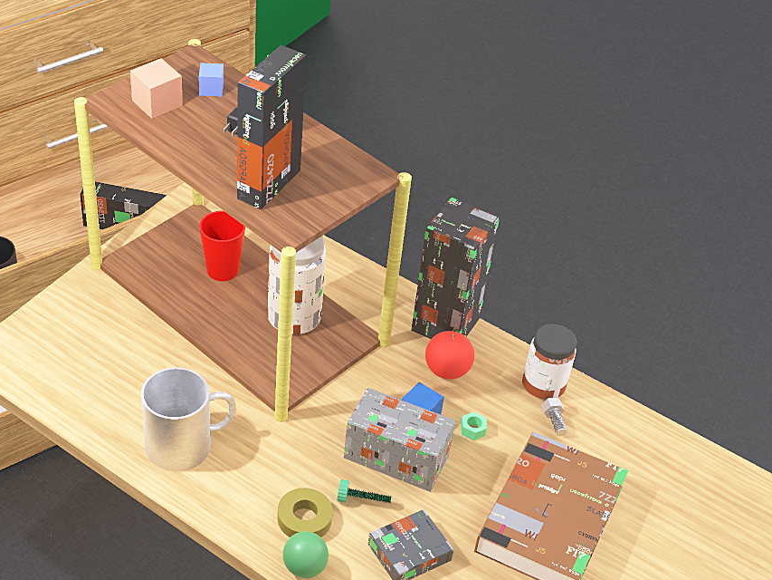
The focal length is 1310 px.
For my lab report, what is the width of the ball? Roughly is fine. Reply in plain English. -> The true width of the ball is 5 cm.
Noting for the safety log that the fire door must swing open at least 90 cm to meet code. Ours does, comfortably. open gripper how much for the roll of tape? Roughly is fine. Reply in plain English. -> The roll of tape measures 7 cm across.
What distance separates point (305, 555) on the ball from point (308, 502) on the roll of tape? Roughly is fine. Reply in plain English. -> The 3D distance between point (305, 555) on the ball and point (308, 502) on the roll of tape comes to 11 cm.
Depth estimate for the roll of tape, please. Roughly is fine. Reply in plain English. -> The camera depth at the roll of tape is 168 cm.
